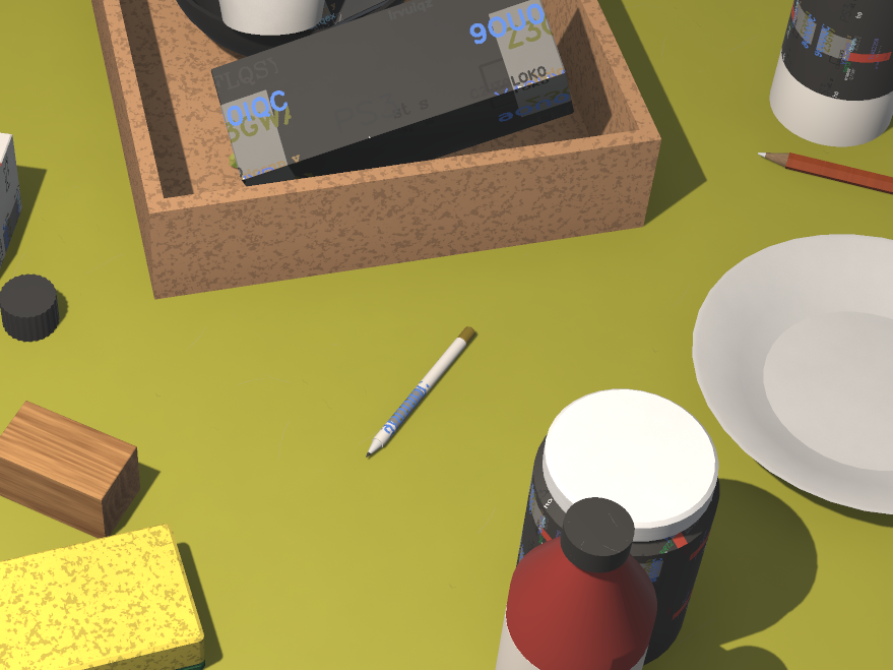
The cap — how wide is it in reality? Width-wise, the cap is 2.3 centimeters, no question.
2.3 centimeters
